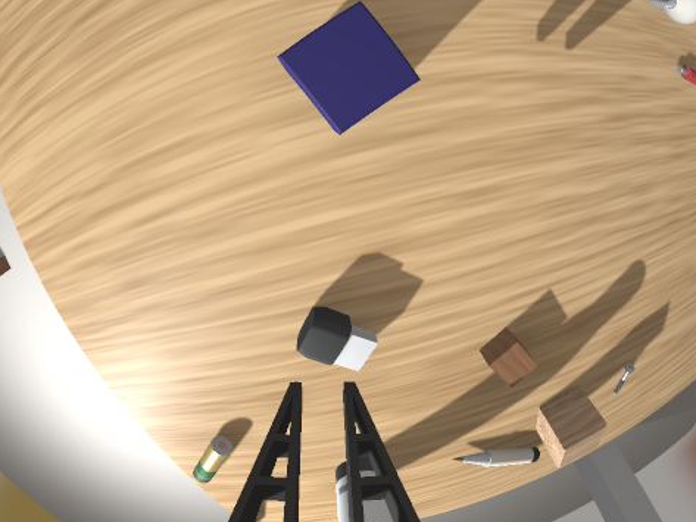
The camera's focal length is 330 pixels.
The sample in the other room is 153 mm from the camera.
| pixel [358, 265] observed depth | 175 mm |
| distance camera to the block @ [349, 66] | 102 mm |
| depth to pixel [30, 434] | 1325 mm |
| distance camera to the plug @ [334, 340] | 169 mm |
